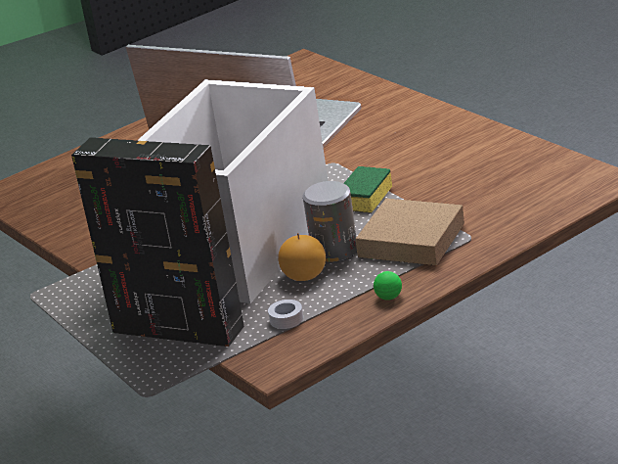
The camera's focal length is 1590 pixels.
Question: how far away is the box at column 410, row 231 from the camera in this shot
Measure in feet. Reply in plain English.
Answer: Close to 8.1 ft.

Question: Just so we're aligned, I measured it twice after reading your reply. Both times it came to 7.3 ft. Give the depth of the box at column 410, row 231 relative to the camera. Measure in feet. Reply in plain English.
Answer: 7.3 ft from the camera.

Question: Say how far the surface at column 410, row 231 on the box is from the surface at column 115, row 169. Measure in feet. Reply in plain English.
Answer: It comes to 1.5 ft.

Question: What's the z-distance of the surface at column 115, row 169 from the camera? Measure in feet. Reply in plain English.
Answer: 6.6 ft.

